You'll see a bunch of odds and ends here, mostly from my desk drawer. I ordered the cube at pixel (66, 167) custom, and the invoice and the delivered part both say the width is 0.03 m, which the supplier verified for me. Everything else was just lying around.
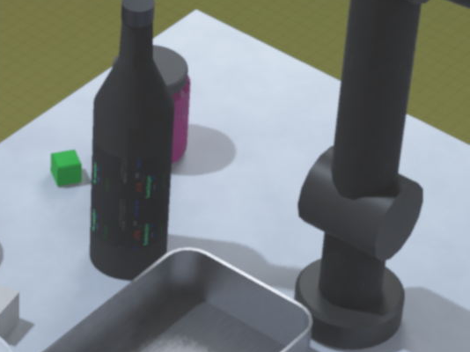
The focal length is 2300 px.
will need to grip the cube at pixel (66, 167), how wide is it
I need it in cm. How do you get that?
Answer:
True size = 3.0 cm (from the question)
There's nothing to calculate: the width is 3.0 cm.
